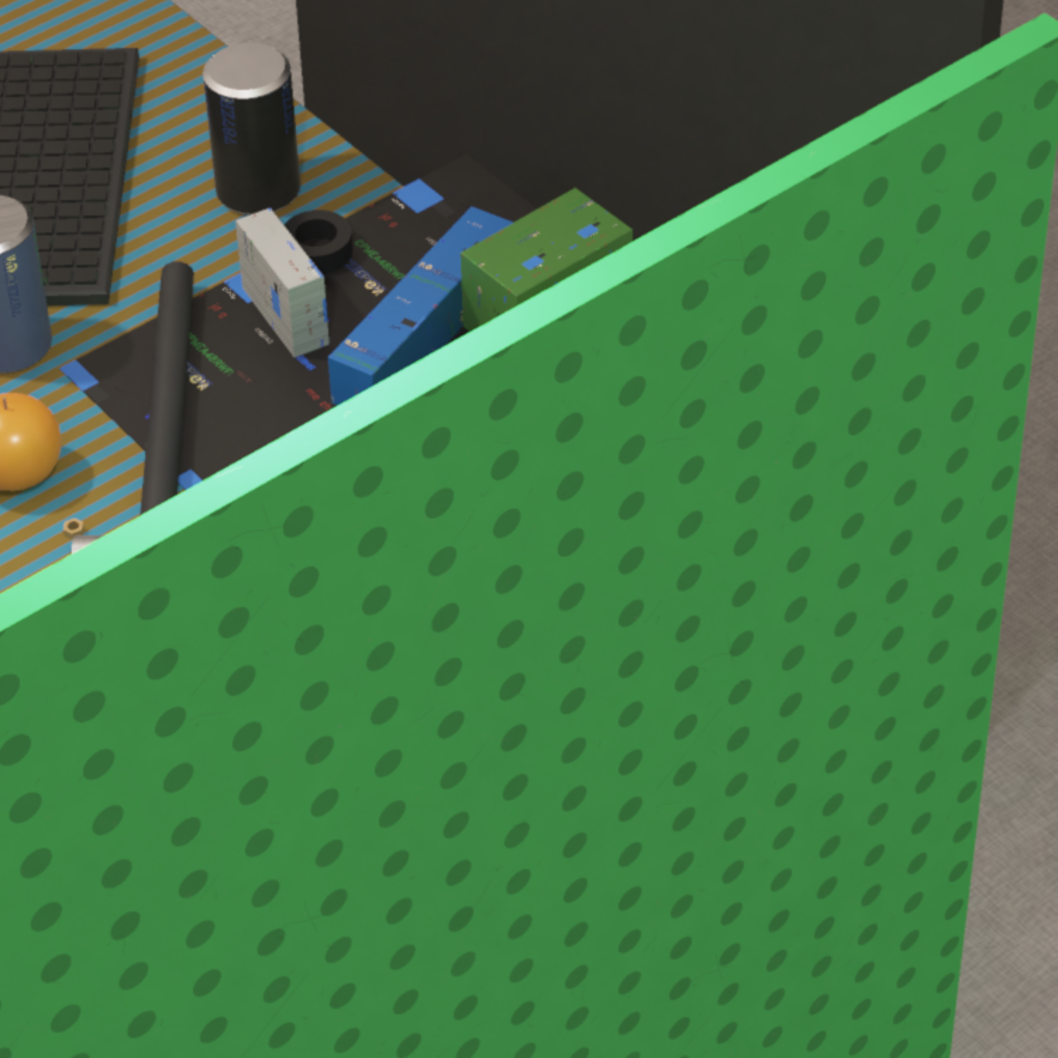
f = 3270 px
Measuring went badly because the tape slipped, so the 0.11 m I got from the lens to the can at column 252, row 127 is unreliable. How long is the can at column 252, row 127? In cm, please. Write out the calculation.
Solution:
Distance from the camera ~ 248.3 cm
Edge pixels: (244, 44), (261, 211)
Size in pixels = sqrt((261 - 244)**2 + (211 - 44)**2) = 168 px
Physical size = distance from the camera * size in pixels / focal length = 248.3 * 168 / 3270 = 12.8 cm
